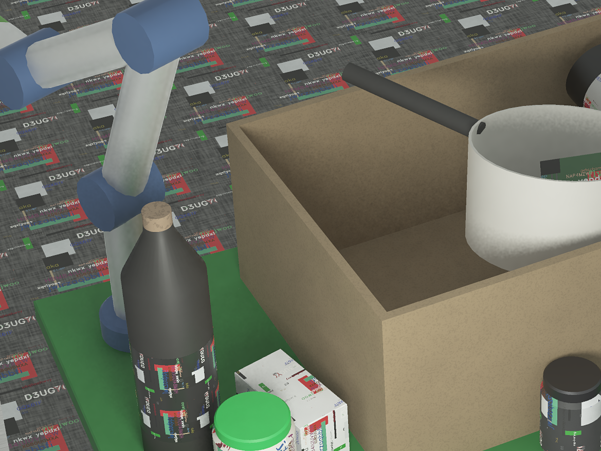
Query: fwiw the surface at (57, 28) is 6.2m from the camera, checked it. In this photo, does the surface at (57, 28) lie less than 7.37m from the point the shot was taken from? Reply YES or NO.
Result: YES.
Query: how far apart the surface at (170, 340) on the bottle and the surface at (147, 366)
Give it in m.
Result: It comes to 0.06m.
